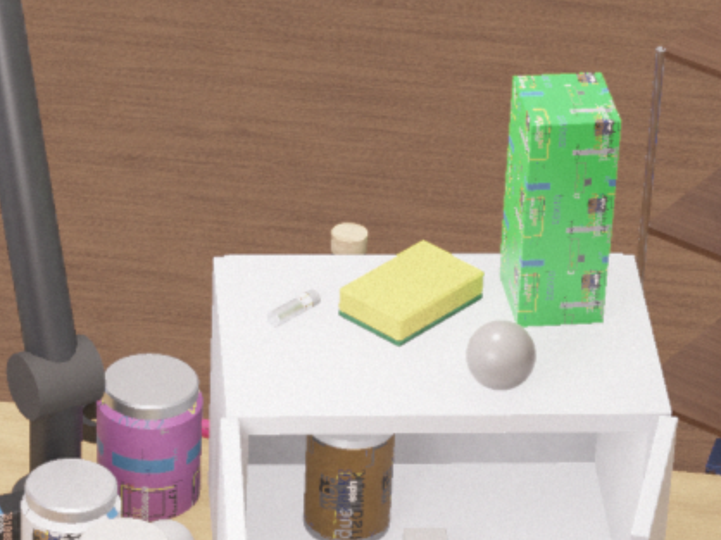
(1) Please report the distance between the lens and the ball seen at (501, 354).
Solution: The ball seen at (501, 354) has a depth from the camera of 332 cm.
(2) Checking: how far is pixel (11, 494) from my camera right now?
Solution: Along the camera's viewing axis, pixel (11, 494) is 348 cm out.
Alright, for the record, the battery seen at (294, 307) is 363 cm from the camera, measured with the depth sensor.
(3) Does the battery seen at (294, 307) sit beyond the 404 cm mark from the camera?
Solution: no
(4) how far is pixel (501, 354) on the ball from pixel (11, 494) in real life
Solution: Going straight from pixel (501, 354) on the ball to pixel (11, 494) covers 47 cm.
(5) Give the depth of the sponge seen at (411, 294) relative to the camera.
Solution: The sponge seen at (411, 294) has a depth from the camera of 363 cm.
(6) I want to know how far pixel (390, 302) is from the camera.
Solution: Pixel (390, 302) has a depth from the camera of 361 cm.
